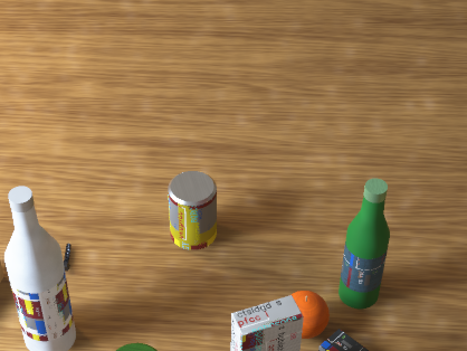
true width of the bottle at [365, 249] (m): 0.06
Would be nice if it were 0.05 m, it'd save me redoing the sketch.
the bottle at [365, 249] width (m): 0.06
